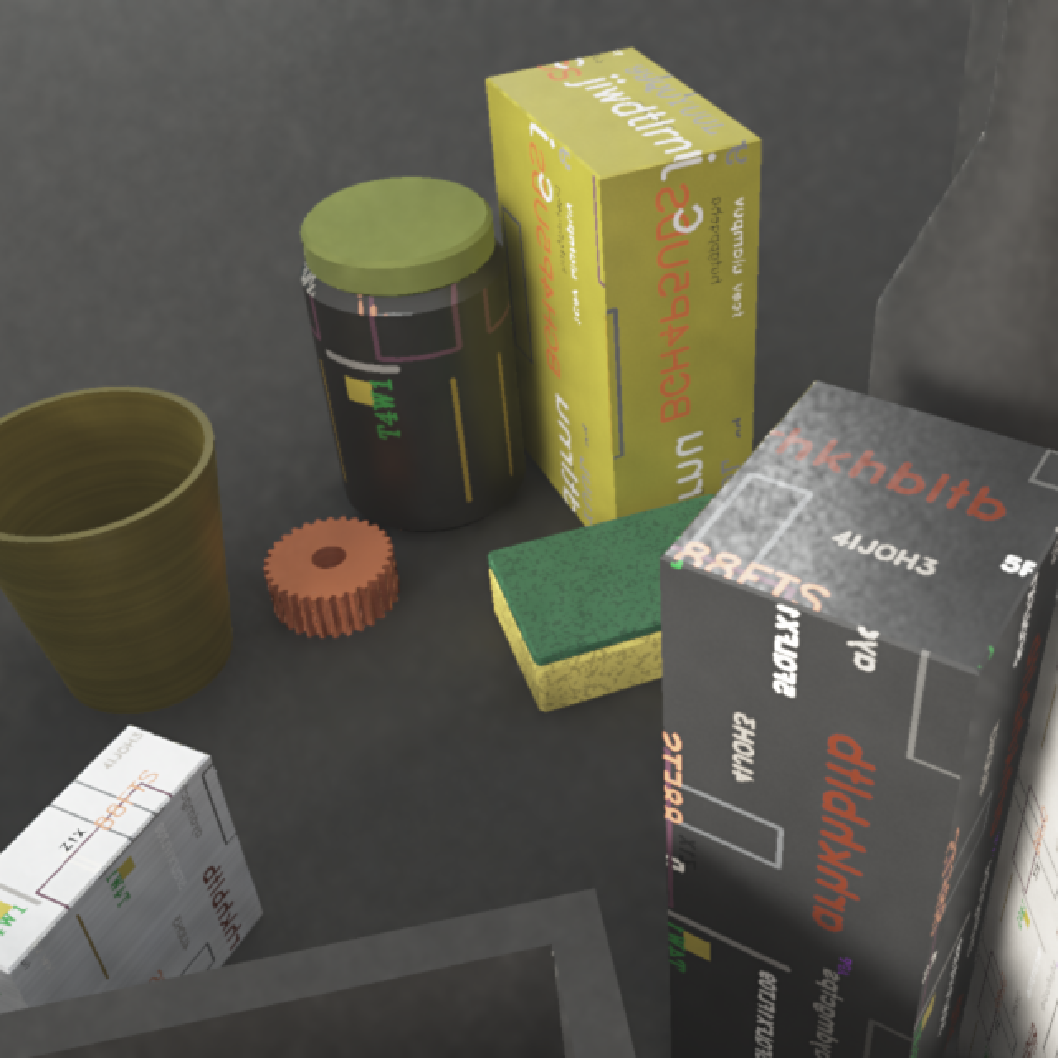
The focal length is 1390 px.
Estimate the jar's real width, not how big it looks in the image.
7.6 centimetres
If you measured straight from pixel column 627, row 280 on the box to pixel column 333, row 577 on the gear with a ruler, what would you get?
16.5 centimetres
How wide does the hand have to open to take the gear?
4.9 centimetres
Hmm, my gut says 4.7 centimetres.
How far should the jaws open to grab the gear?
4.9 centimetres
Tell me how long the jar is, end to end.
14.3 centimetres
